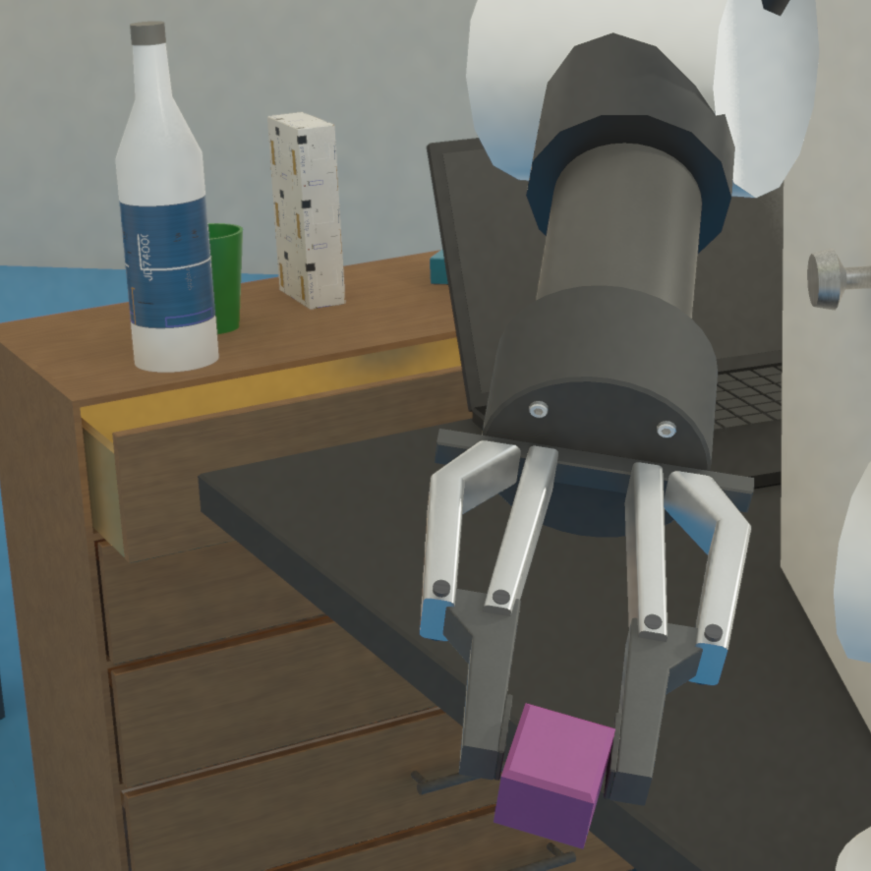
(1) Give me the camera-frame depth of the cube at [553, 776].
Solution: Maybe 47 centimeters.
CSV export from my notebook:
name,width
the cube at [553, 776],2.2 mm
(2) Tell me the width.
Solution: About 2.2 centimeters, going by the photo. Is 2.2 mm a typo?
